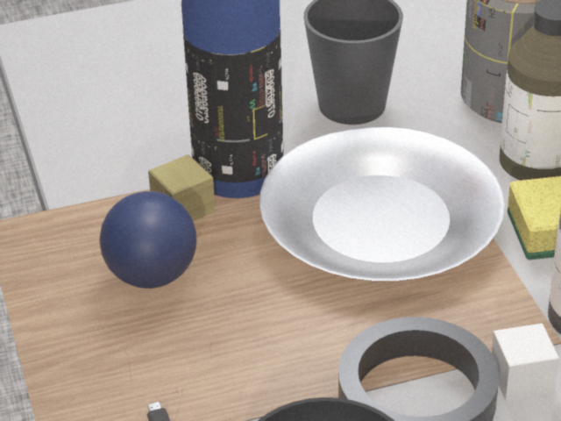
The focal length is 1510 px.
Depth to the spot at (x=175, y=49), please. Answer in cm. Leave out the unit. 128.4
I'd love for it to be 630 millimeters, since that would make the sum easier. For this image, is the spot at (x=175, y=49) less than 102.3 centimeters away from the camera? nope
